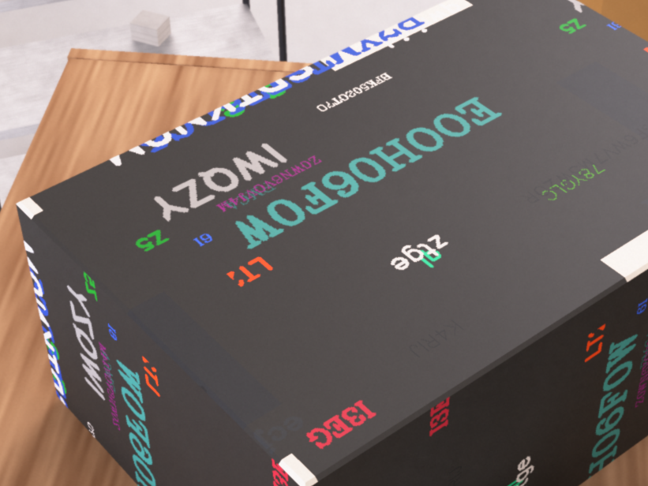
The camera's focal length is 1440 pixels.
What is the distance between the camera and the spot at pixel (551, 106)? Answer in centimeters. 34.4 cm
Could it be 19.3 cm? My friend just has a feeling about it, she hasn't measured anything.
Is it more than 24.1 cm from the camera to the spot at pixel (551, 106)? Yes
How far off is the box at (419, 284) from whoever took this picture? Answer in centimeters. 29.9 cm
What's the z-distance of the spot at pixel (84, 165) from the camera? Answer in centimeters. 43.5 cm
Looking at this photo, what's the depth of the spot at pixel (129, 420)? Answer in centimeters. 32.6 cm
